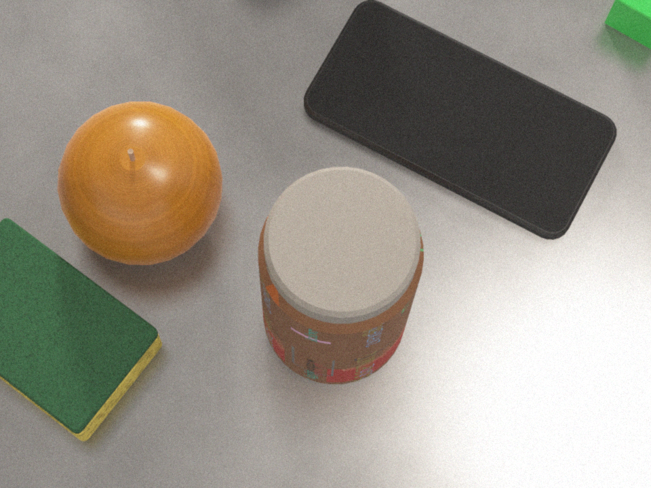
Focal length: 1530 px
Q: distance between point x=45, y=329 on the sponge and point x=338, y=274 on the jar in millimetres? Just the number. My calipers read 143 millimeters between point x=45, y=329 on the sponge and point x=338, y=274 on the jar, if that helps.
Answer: 143
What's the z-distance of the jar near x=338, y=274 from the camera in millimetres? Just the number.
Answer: 511
